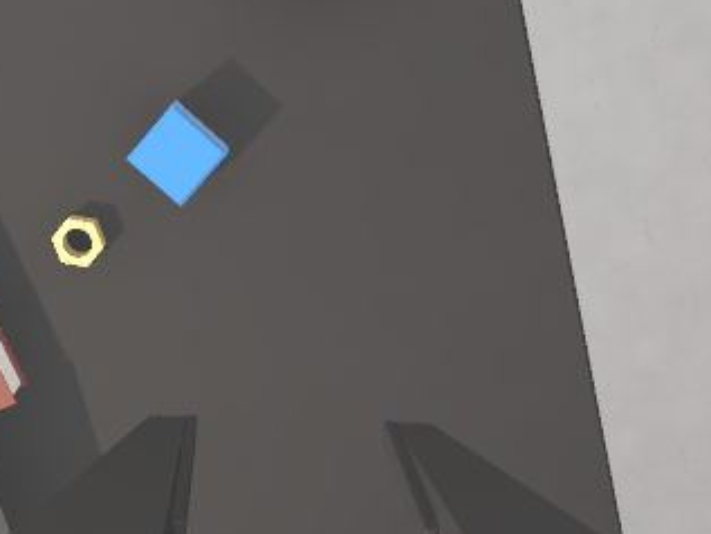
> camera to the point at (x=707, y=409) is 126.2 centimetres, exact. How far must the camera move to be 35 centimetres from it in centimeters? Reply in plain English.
It works out to 91.2 centimetres.
